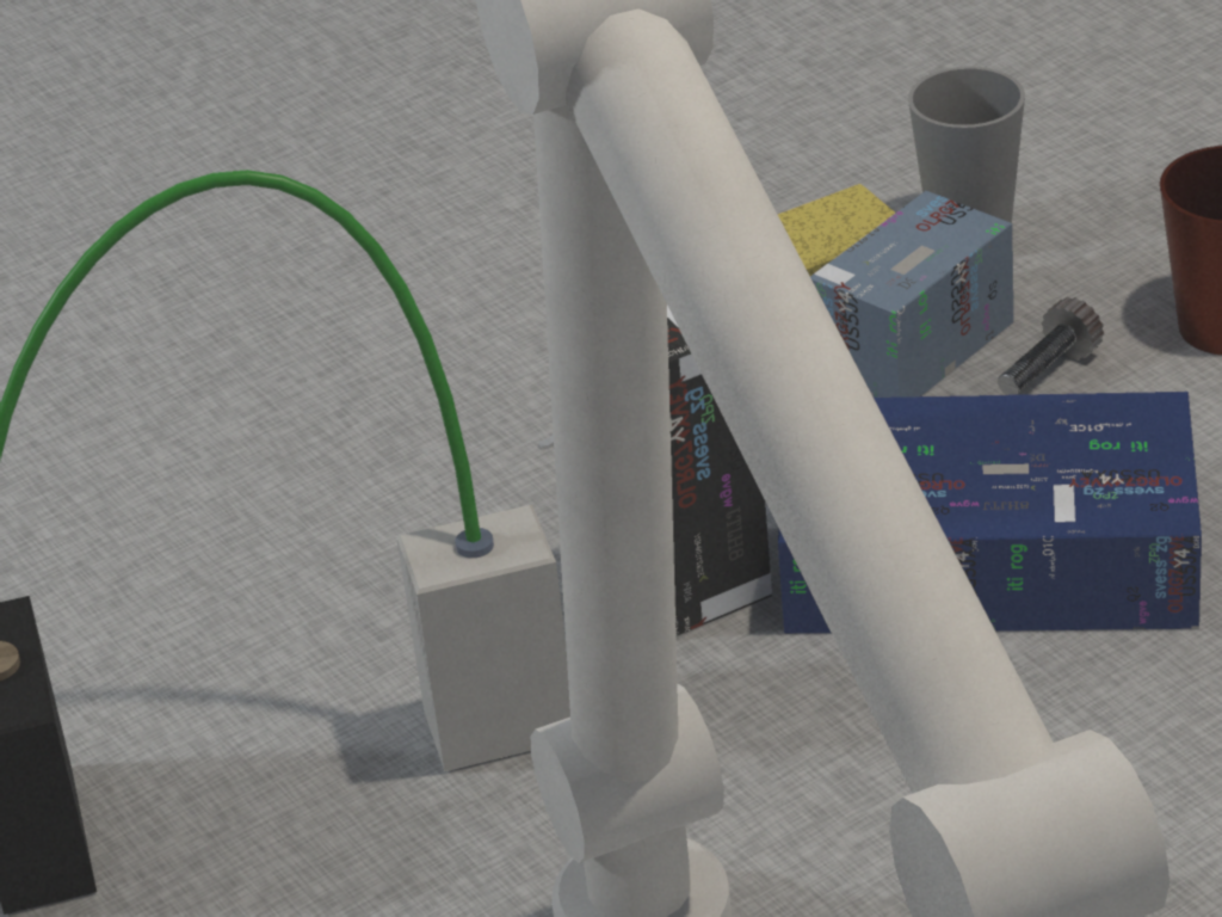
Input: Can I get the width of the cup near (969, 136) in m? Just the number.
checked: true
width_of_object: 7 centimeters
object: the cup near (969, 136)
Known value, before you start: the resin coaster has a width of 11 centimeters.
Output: 0.07
